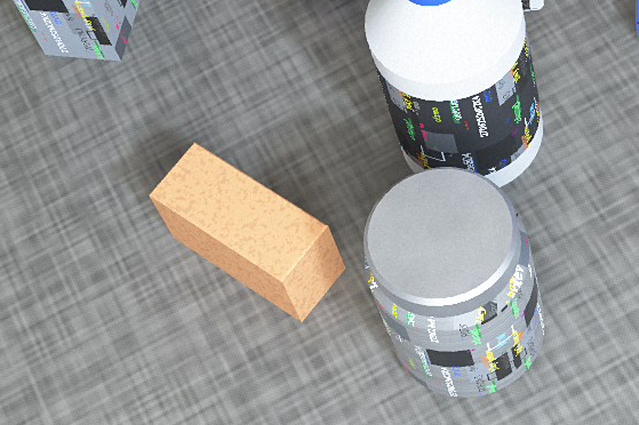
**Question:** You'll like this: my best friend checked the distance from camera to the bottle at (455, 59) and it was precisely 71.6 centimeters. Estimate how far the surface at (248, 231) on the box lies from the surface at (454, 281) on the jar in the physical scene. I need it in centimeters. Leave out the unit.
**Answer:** 11.8

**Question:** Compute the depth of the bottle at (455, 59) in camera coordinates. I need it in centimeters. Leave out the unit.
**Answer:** 71.6

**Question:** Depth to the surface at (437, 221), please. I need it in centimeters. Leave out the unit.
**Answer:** 69.3

